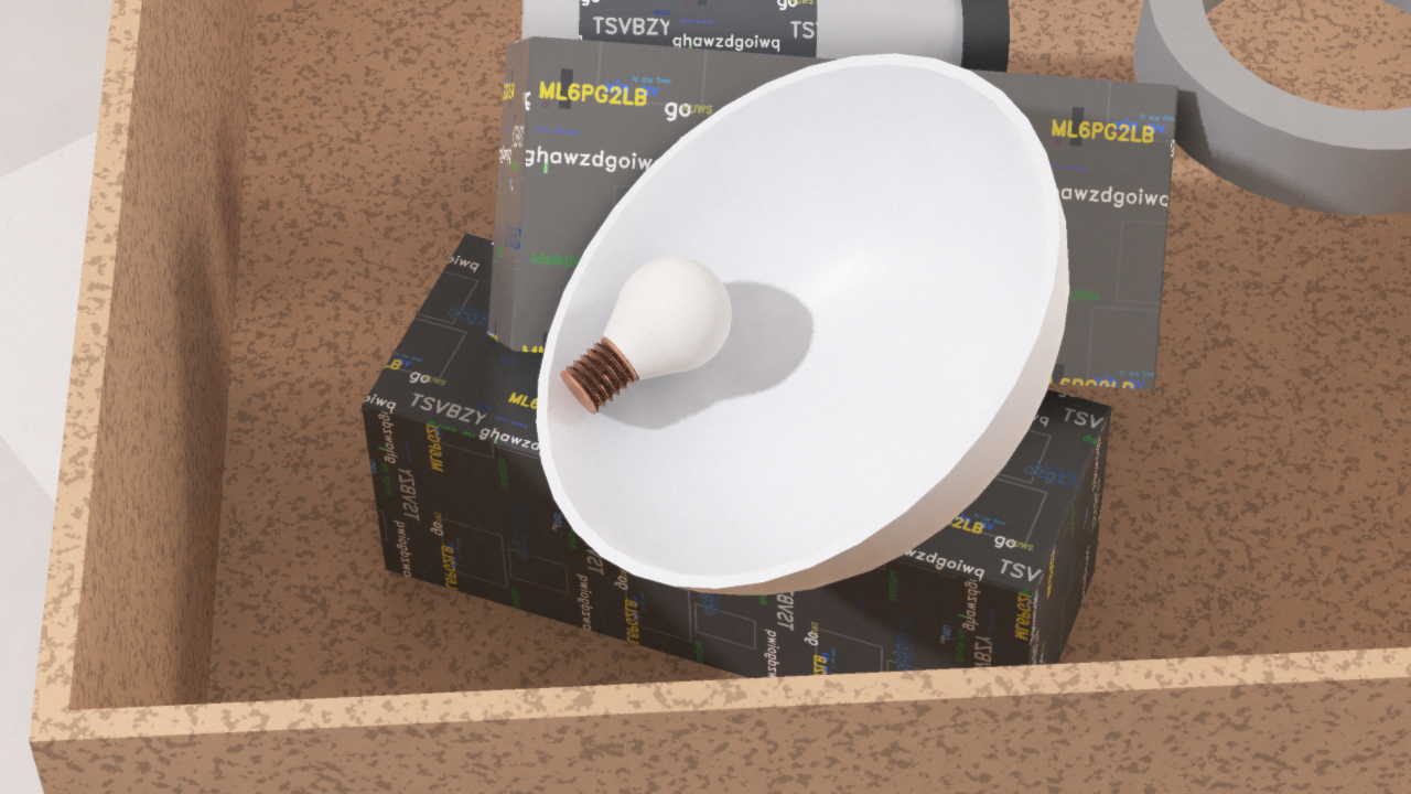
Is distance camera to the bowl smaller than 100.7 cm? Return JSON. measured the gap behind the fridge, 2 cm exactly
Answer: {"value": true}
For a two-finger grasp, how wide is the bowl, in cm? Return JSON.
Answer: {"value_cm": 14.1}
